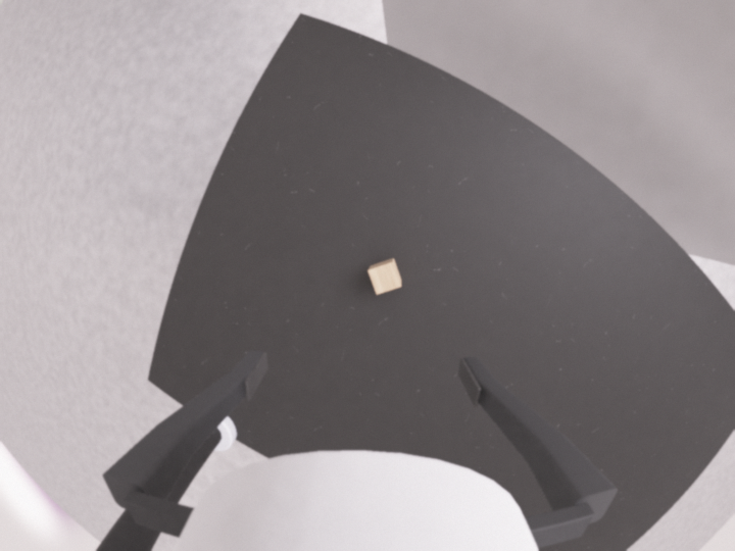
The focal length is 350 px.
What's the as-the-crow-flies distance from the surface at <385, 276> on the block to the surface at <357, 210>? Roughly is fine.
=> 0.09 m
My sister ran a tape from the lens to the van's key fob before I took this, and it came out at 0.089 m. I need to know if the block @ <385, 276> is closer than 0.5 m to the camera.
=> Yes
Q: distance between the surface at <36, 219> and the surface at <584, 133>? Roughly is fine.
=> 2.81 m
